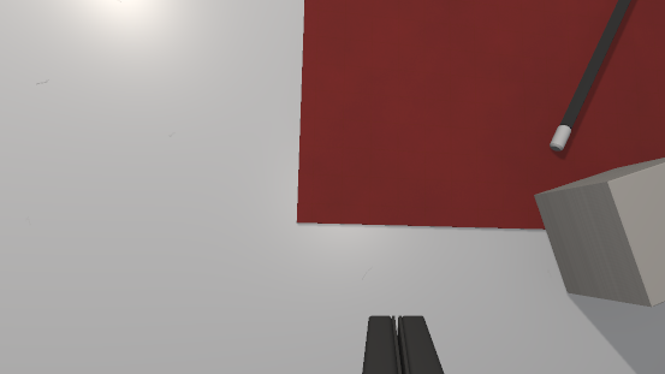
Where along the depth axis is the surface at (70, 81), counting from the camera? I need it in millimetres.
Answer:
The camera is 208mm from the surface at (70, 81).
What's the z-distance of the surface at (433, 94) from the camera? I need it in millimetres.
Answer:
The camera is 230mm from the surface at (433, 94).
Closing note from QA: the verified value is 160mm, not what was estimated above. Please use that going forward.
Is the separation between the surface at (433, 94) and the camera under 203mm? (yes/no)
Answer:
Yes.
